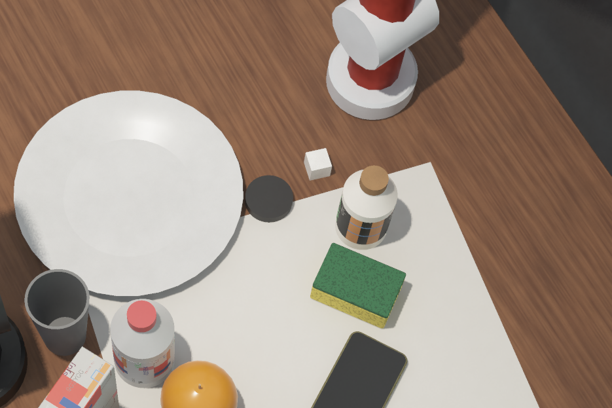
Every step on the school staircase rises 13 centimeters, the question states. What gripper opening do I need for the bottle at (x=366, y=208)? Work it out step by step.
Depth ≈ 152.3 cm
Opposite edges: (340, 200), (392, 214)
Size in the image = √((392 − 340)² + (214 − 200)²) = 54 px
Focal length ≈ 1400 px
Actual size = depth × size in the image ÷ focal length = 152.3 × 54 ÷ 1400 = 5.9 cm
